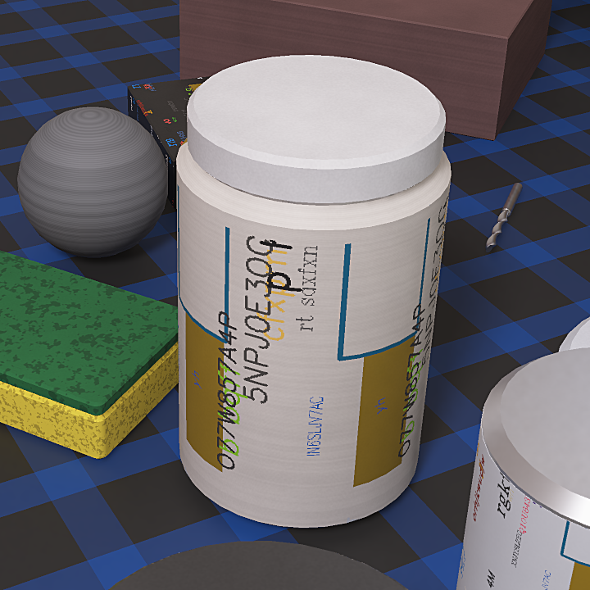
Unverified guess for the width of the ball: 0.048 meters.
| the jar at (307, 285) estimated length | 0.157 meters |
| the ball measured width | 0.065 meters |
